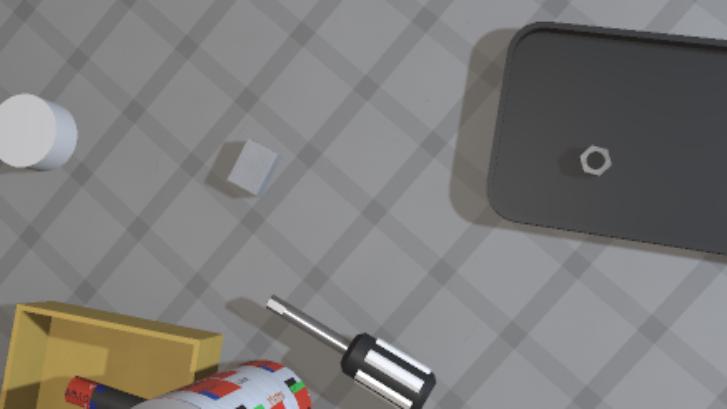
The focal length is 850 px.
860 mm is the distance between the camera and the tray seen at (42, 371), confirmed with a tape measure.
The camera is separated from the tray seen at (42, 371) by 860 mm.
